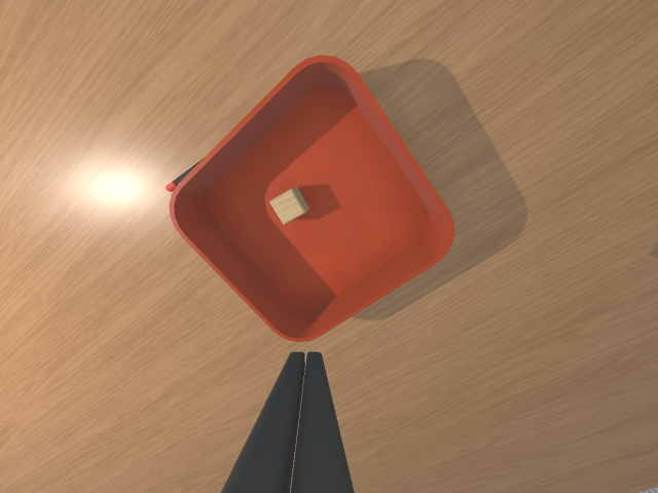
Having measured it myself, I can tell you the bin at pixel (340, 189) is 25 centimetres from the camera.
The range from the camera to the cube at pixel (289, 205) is 23.3 centimetres.
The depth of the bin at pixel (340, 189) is 25 centimetres.
